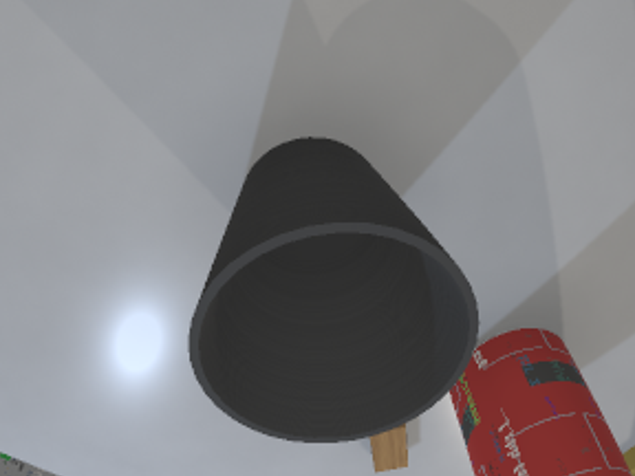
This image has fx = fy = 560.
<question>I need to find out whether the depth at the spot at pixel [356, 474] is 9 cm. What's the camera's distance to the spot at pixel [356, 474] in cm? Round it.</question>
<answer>around 35 cm</answer>
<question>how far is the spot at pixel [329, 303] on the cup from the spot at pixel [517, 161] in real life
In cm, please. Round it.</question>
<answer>around 11 cm</answer>
